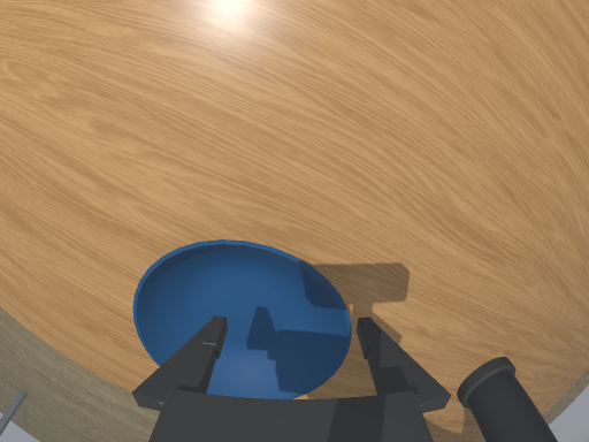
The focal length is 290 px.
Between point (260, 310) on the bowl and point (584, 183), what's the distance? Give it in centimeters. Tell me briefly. Between point (260, 310) on the bowl and point (584, 183), the distance is 37.6 cm.
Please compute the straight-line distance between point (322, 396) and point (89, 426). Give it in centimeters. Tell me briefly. As the crow flies, point (322, 396) to point (89, 426) is 258.3 cm.
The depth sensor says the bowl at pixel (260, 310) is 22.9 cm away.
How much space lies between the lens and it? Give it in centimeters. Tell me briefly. Along the camera's viewing axis, the bowl at pixel (260, 310) is 22.9 cm out.
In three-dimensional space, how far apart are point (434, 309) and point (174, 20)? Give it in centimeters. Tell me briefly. A string stretched from point (434, 309) to point (174, 20) would measure 32.4 cm.
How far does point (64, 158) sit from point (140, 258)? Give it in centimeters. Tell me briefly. Measured point to point, point (140, 258) and point (64, 158) are 11.1 cm apart.
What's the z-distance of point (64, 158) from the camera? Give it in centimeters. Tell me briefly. The depth of point (64, 158) is 18.3 cm.
